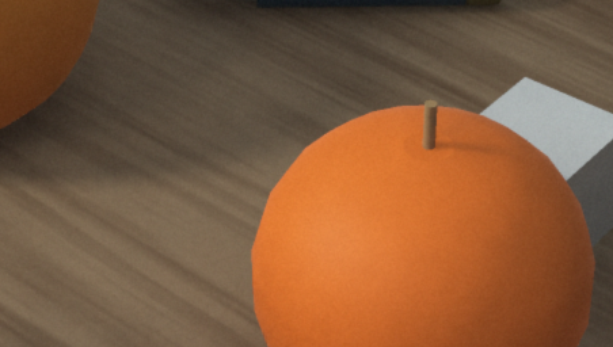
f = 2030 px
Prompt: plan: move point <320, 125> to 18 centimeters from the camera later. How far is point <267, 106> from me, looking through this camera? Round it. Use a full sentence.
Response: Point <267, 106> sits 52 centimeters from the camera.

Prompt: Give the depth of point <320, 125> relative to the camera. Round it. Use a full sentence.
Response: The depth of point <320, 125> is 51 centimeters.

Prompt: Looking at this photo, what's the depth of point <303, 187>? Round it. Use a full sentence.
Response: Point <303, 187> has a depth from the camera of 40 centimeters.

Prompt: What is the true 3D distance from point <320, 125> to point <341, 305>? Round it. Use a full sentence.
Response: Taking depth into account, point <320, 125> and point <341, 305> are 13 centimeters apart.

